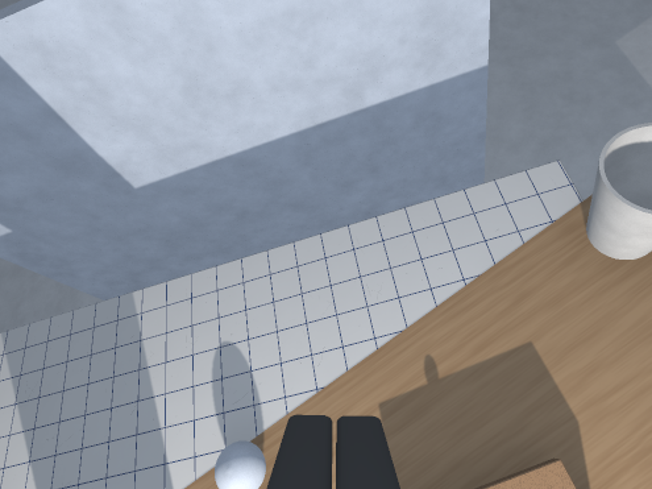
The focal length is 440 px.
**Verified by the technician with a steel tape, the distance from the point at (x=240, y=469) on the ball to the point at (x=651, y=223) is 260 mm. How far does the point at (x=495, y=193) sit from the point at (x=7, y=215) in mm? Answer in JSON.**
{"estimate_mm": 532}

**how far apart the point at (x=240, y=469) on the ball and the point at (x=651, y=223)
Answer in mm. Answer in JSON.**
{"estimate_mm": 260}

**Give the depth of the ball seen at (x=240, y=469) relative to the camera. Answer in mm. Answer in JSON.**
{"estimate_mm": 263}

